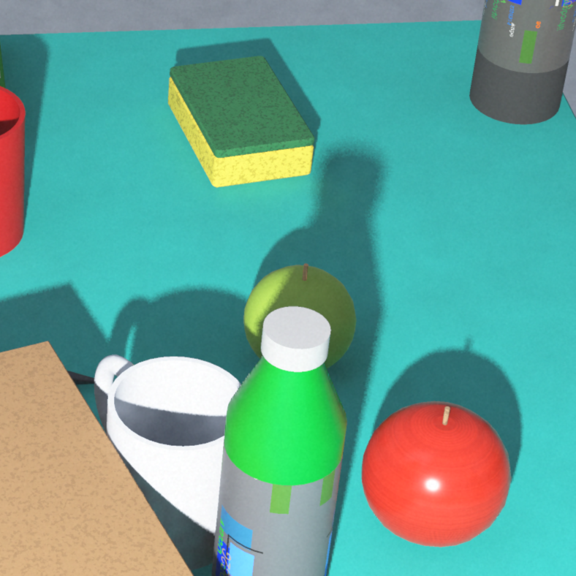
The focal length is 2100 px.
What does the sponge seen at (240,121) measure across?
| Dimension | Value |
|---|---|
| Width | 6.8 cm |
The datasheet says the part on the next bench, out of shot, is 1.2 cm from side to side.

6.8 cm

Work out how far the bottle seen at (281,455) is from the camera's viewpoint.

84.9 cm

